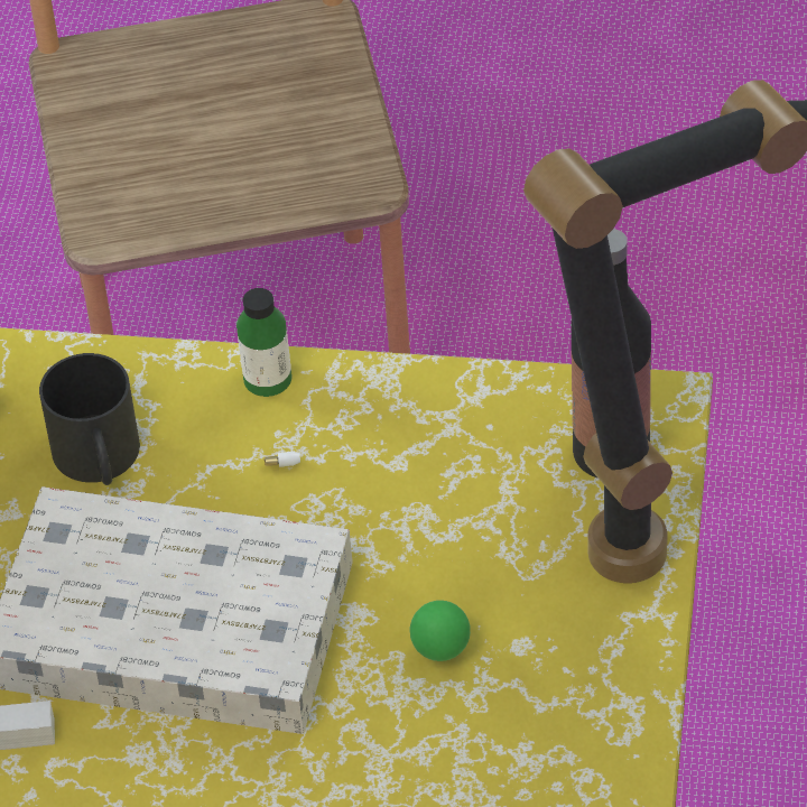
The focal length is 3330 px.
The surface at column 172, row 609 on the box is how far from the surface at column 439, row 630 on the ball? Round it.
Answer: 25 centimetres.
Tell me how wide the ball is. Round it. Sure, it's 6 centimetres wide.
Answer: 6 centimetres.
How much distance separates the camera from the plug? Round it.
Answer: 350 centimetres.
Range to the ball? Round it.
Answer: 329 centimetres.
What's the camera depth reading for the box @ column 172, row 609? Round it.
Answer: 332 centimetres.
